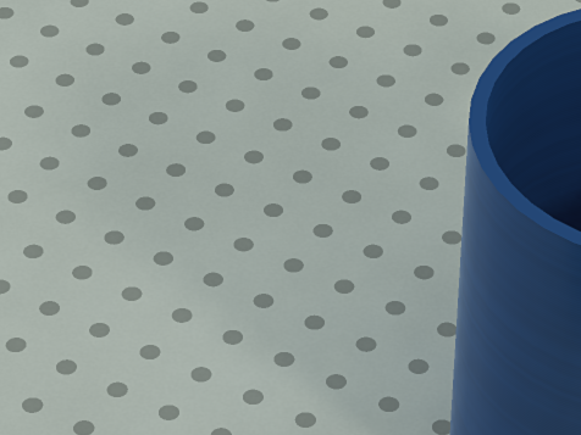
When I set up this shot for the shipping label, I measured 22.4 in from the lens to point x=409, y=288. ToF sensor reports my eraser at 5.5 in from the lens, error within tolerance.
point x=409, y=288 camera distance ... 22.4 in
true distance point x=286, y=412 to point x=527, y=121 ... 2.7 in
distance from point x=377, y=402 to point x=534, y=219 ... 3.2 in
